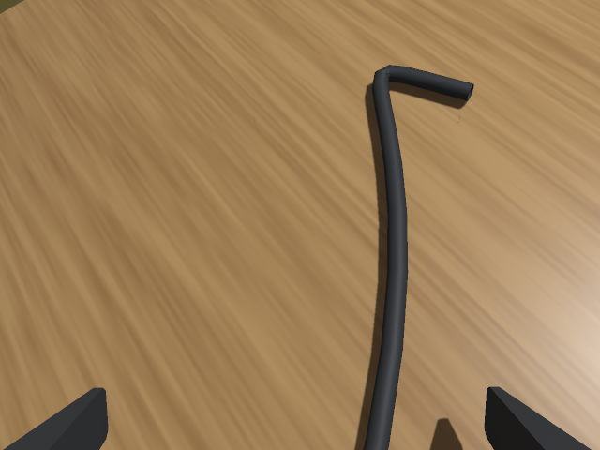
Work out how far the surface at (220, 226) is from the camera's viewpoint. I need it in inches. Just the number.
7.3
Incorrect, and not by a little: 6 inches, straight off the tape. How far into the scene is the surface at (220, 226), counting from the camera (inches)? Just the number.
6
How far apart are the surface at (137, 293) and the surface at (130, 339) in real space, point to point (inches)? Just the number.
0.5
